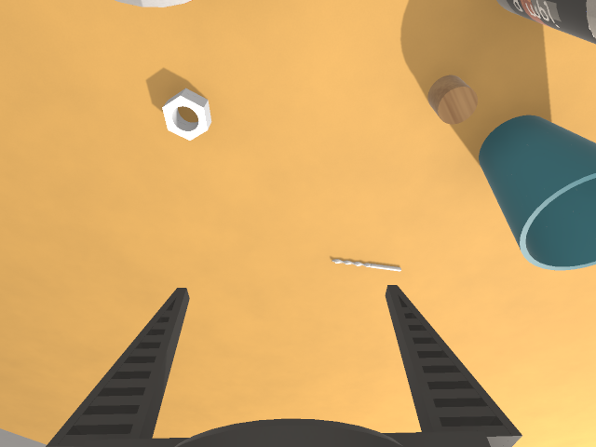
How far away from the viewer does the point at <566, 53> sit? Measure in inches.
8.2
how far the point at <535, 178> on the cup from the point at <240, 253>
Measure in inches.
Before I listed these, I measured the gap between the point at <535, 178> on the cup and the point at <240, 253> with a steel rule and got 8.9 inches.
8.9
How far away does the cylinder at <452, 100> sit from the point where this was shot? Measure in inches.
8.1
